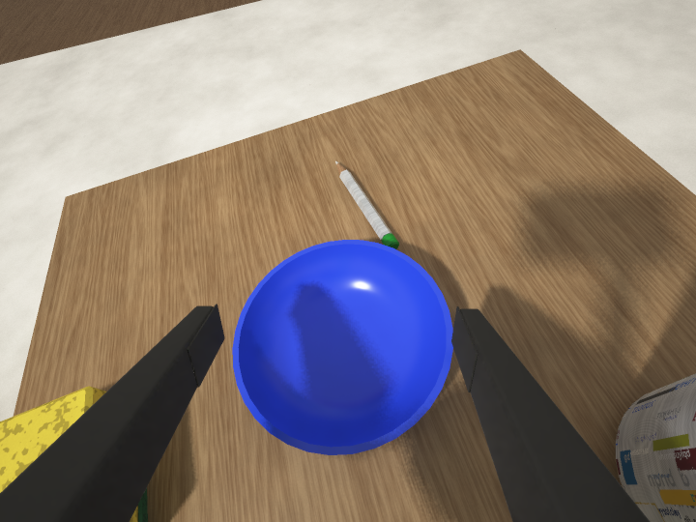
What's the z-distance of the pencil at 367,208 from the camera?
about 23.1 cm
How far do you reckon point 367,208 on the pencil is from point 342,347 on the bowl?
about 9.2 cm
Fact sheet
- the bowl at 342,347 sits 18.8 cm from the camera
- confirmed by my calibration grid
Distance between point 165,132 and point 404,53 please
about 24 cm
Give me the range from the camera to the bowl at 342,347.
18.8 cm
